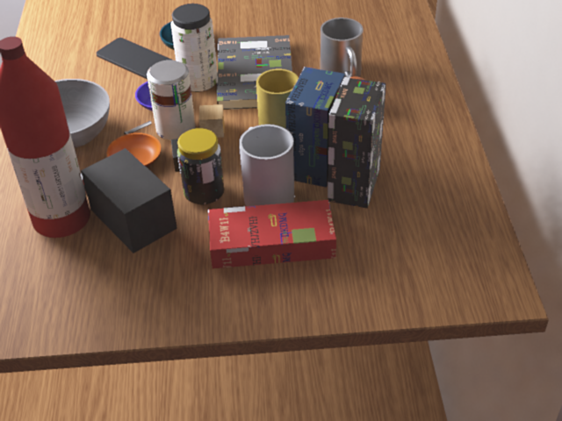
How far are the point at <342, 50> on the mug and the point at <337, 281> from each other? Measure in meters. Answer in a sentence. It's about 0.472 m.
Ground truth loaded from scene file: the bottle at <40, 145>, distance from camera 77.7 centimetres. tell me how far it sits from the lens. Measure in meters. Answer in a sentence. That's 0.777 m.
